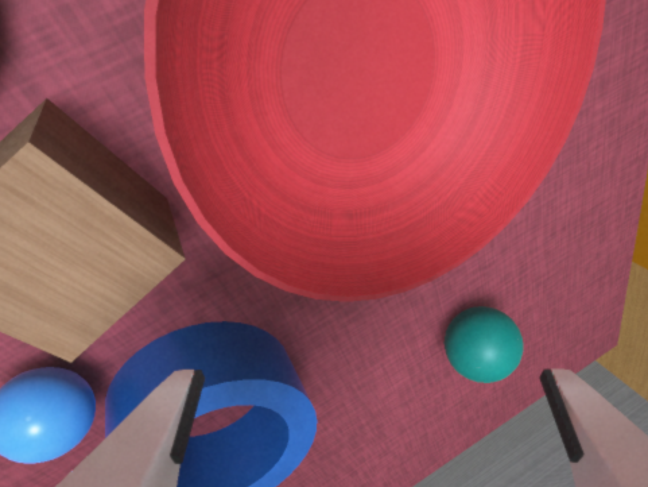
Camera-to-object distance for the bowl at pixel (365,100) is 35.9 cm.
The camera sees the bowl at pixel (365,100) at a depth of 35.9 cm.
